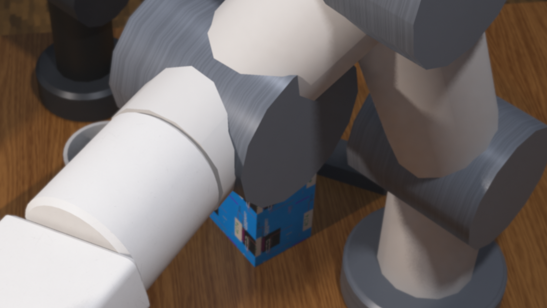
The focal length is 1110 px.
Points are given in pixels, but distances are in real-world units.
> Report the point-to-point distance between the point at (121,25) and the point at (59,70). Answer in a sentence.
The segment joining the point at (121,25) and the point at (59,70) has a length of 147.4 centimetres.
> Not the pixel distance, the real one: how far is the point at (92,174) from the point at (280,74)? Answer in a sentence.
The segment joining the point at (92,174) and the point at (280,74) has a length of 11.1 centimetres.
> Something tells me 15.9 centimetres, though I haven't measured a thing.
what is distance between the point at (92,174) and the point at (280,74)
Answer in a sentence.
The vector from the point at (92,174) to the point at (280,74) has a length of 11.1 centimetres.
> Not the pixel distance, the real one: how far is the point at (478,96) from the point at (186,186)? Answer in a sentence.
In the real scene, the point at (478,96) and the point at (186,186) are separated by 19.9 centimetres, point to point.
